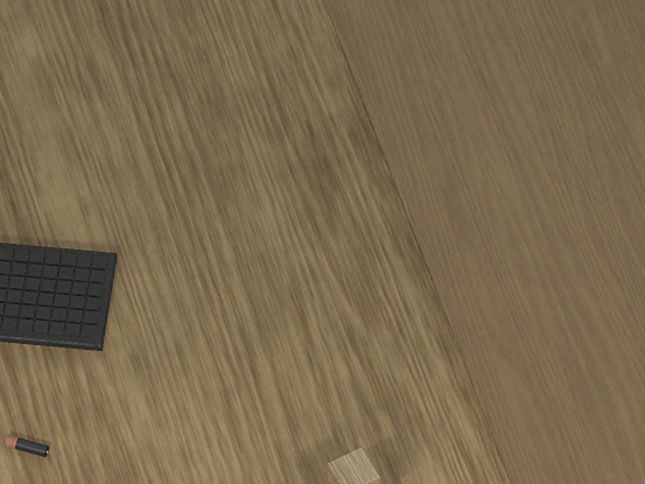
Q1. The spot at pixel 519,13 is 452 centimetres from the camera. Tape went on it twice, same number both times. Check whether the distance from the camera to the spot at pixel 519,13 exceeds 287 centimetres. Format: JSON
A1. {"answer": true}

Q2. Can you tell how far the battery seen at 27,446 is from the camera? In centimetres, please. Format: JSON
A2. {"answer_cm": 348}

